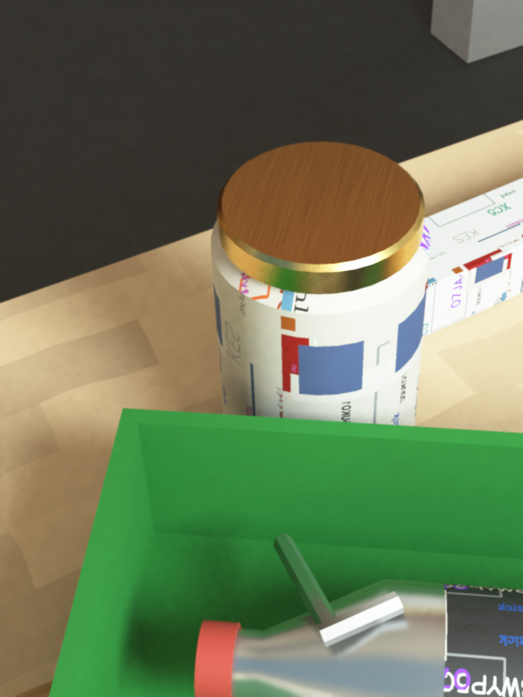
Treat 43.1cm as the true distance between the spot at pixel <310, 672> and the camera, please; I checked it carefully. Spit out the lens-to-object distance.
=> It's 43.1cm.
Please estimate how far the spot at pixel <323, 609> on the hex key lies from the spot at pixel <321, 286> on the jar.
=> It comes to 11.8cm.
